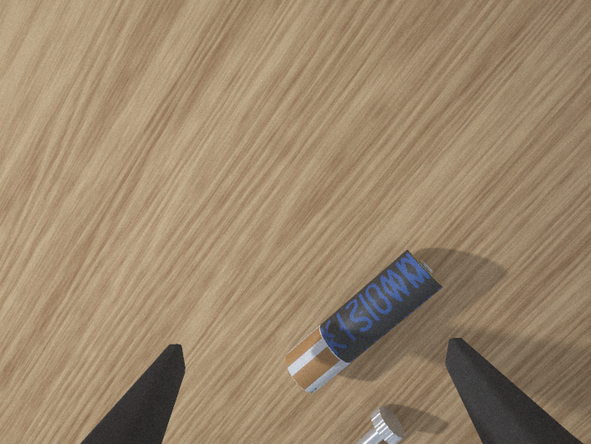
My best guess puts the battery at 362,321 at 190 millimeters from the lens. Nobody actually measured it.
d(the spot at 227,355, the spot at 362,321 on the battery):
64 millimeters
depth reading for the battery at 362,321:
130 millimeters
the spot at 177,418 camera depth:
165 millimeters
